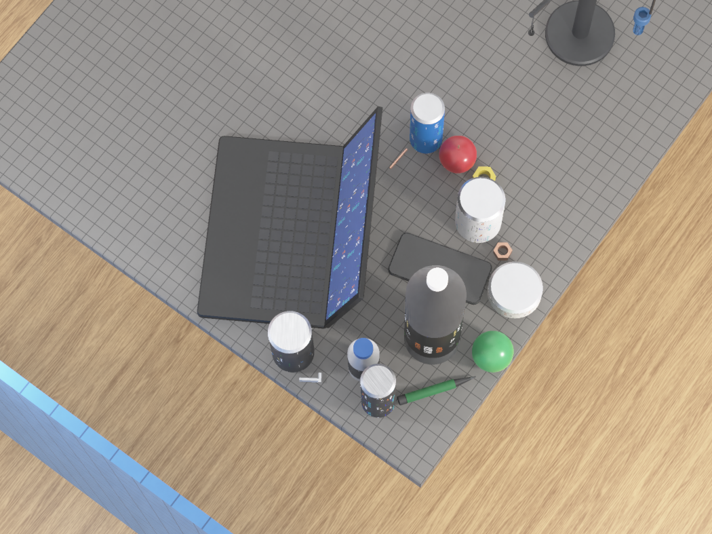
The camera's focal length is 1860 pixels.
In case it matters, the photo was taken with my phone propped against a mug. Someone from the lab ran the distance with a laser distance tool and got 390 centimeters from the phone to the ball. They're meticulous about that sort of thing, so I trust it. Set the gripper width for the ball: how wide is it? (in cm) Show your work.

Distance ≈ 390.0 cm (given)
Endpoints: (472, 351), (512, 351)
Span in the image = 512 - 472 = 40 px
Real span = distance × span in the image / focal length = 390.0 × 40 / 1860 = 8.4 cm
